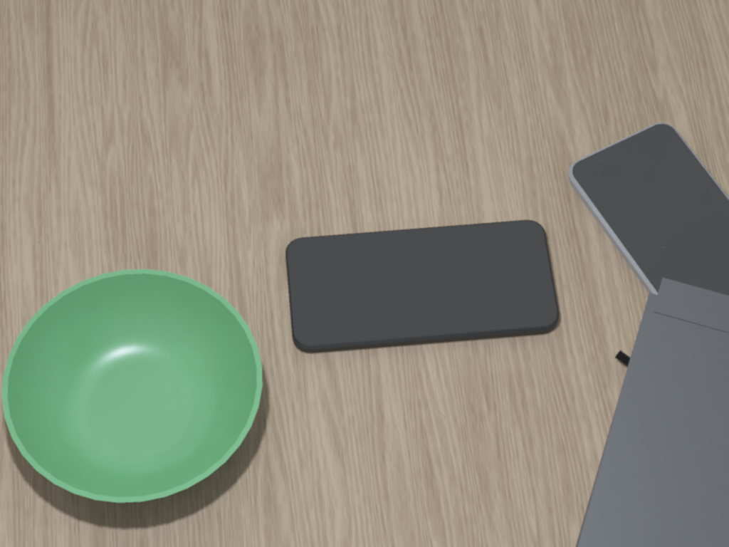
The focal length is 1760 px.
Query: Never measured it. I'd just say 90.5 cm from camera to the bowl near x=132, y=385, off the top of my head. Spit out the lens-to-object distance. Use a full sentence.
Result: Measured from the camera, the bowl near x=132, y=385 is 101.3 cm away.
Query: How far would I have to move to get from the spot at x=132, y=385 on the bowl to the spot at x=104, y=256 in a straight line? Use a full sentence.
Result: As the crow flies, the spot at x=132, y=385 on the bowl to the spot at x=104, y=256 is 9.2 cm.
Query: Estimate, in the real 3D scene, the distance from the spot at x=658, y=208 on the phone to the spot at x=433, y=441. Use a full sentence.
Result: The vector from the spot at x=658, y=208 on the phone to the spot at x=433, y=441 has a length of 20.6 cm.
